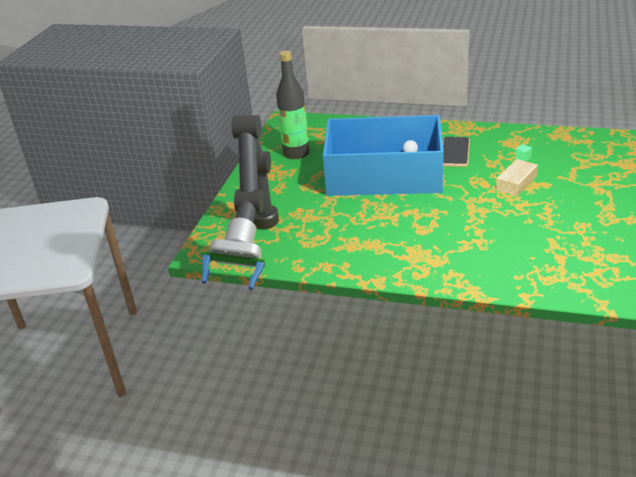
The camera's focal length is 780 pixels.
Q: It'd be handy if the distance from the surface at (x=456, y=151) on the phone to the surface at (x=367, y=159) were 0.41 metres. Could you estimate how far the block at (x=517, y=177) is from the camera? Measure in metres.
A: 1.97
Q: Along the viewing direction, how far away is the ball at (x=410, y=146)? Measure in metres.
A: 2.08
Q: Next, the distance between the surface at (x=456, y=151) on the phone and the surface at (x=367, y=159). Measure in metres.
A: 0.32
